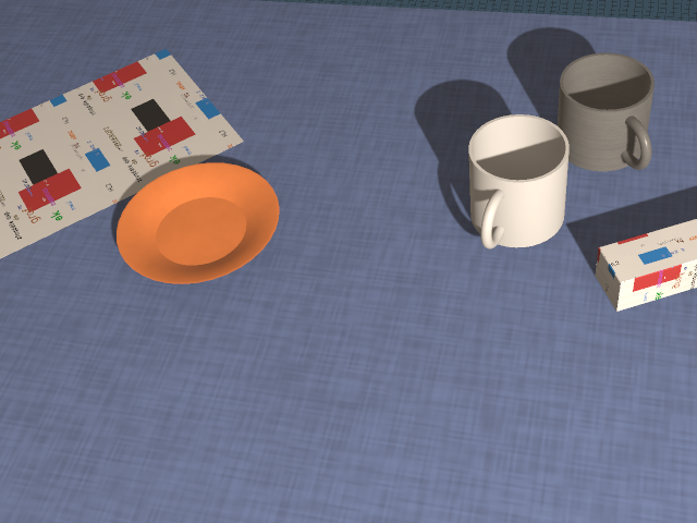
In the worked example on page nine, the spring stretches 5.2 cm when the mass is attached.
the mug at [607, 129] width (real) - 8.5 cm
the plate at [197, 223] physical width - 16.2 cm
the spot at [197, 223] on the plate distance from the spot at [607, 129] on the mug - 41.2 cm
